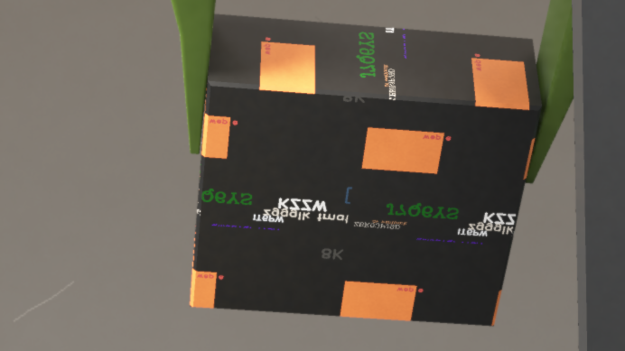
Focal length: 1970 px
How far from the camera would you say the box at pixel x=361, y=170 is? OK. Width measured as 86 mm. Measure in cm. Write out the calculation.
Real span = 8.6 cm (as stated)
Endpoints: (200, 160), (523, 185)
Span in the image = √((523 - 200)² + (185 - 160)²) = 324 px
Distance = focal length × real span / span in the image = 1970 × 8.6 / 324 = 52.3 cm
